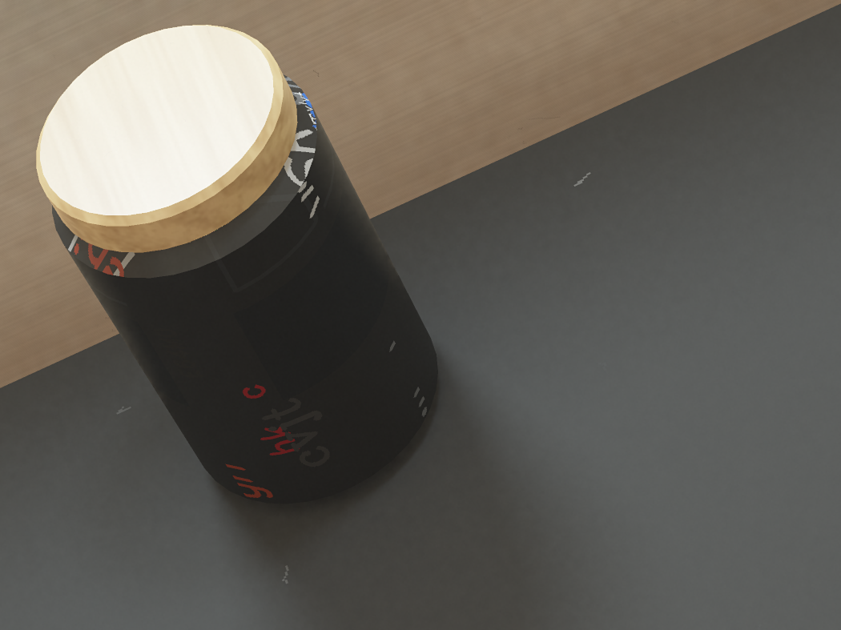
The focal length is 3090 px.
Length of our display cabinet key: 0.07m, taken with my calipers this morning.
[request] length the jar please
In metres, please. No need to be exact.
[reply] It's 0.14m long.
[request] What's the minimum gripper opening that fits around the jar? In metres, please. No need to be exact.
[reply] Close to 0.08m.
